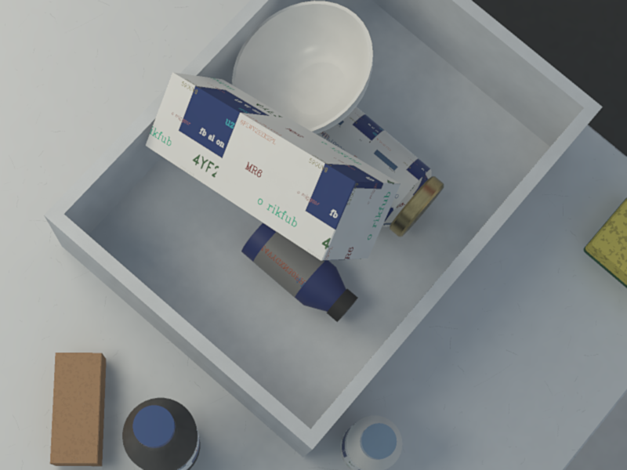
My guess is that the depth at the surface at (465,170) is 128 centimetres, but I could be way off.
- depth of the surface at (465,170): 120.1 centimetres
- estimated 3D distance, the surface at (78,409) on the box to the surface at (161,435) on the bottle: 20.8 centimetres
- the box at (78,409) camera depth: 108.2 centimetres
